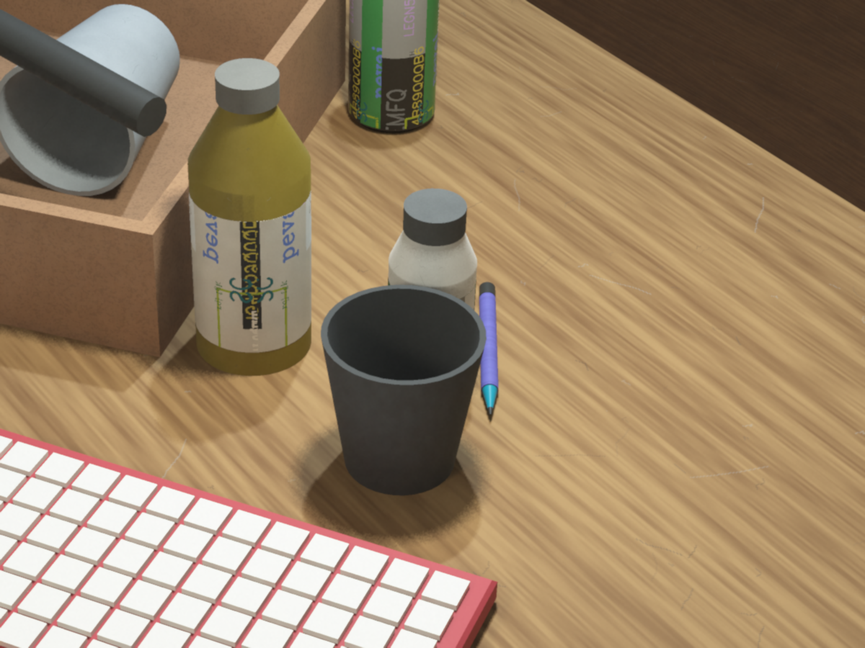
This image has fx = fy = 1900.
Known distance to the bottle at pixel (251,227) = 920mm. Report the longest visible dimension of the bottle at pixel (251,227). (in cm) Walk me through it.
Distance = 92.0 cm, as given
Endpoints: (246, 58), (254, 375)
Span in pixels = sqrt((254 - 246)**2 + (375 - 58)**2) = 317 px
True span = distance * span in pixels / focal length = 92.0 * 317 / 1900 = 15.3 cm
